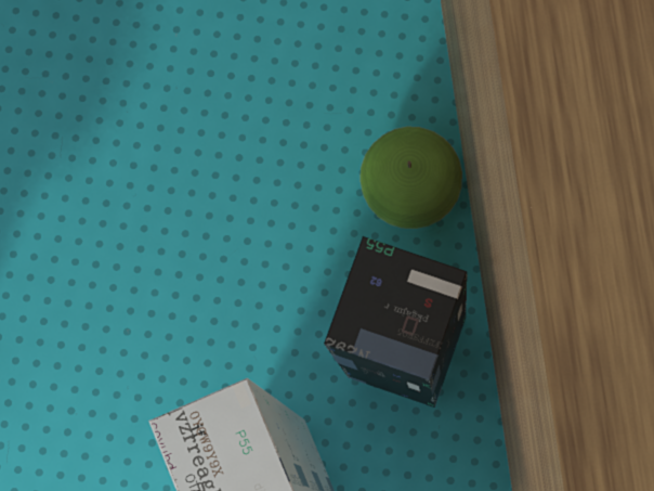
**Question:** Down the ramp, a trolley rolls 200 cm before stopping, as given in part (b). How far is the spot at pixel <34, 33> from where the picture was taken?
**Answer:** 113 cm

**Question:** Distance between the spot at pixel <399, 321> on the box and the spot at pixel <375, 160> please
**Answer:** 19 cm

